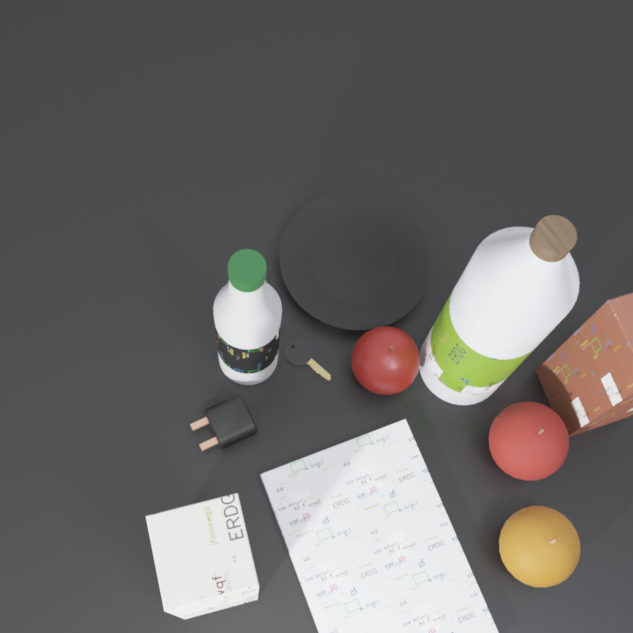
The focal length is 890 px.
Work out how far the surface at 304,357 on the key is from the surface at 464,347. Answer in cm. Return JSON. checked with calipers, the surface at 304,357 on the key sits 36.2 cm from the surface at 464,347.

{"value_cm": 36.2}

